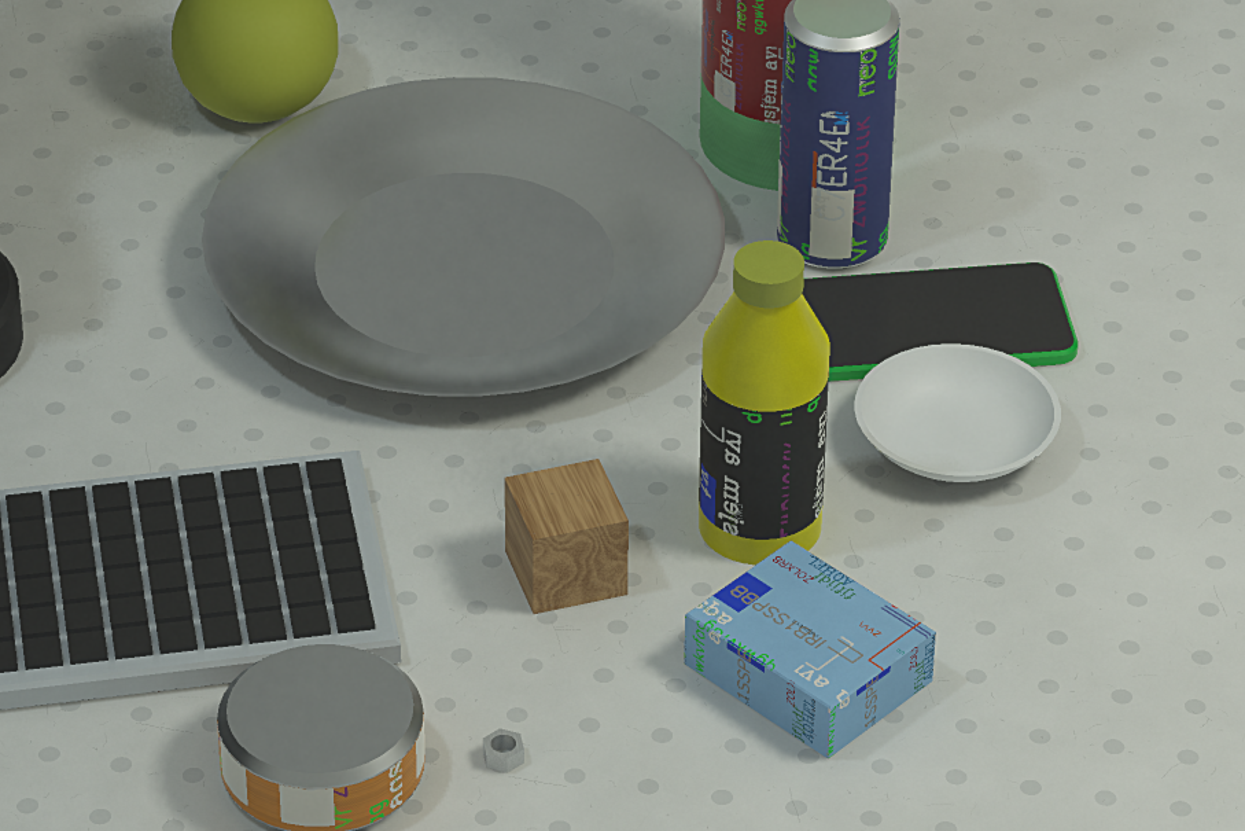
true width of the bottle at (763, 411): 5 cm
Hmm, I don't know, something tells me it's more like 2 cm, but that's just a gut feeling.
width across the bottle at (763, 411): 5 cm
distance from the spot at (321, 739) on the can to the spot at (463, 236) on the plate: 38 cm
